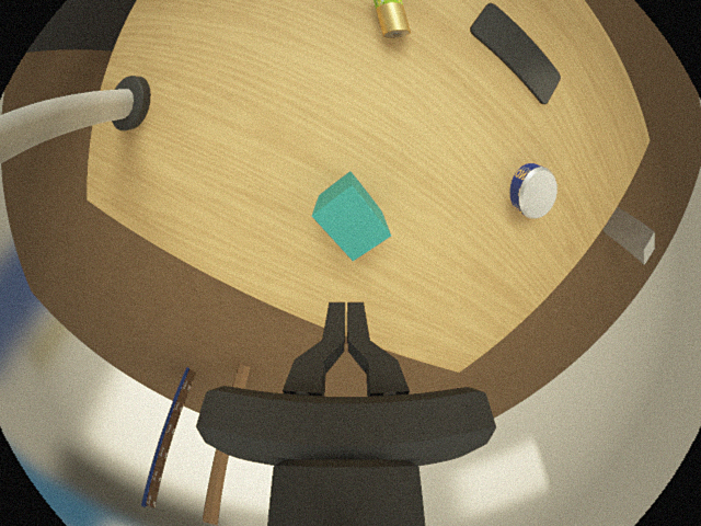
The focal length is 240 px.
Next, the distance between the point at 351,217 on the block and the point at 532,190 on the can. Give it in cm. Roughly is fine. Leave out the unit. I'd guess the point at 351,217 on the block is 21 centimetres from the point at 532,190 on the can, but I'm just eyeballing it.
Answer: 27
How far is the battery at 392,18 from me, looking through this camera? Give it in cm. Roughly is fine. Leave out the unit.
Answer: 16
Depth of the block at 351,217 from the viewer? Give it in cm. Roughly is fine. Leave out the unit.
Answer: 25
